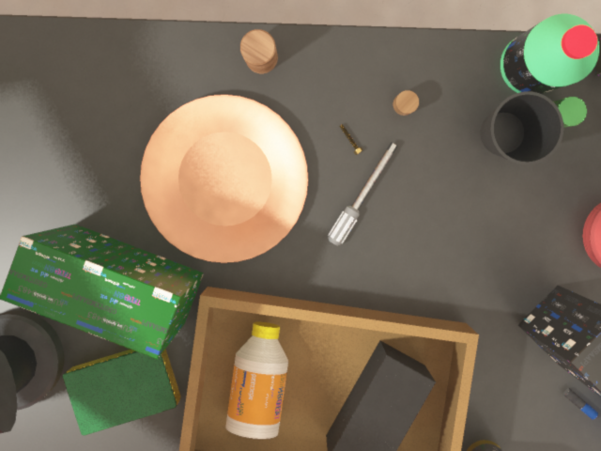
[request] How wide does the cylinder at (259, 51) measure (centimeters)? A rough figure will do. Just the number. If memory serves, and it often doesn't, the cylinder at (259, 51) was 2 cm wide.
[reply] 3
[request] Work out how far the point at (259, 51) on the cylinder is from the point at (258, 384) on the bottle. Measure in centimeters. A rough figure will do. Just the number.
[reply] 36
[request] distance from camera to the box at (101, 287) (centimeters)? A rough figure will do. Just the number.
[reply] 85
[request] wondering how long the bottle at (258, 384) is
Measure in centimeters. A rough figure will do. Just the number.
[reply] 13
